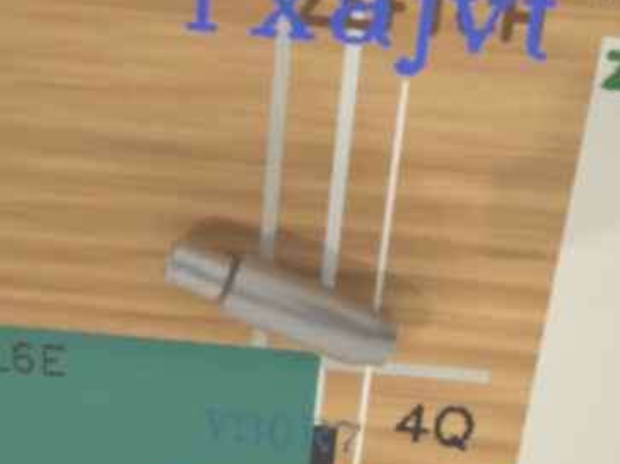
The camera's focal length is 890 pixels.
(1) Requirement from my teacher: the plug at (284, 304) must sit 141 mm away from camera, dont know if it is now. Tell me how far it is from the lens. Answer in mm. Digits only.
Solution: 174
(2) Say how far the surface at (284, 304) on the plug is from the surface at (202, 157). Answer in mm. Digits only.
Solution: 33
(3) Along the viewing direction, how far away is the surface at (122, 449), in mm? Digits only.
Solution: 202
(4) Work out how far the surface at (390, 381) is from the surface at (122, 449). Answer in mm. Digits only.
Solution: 63
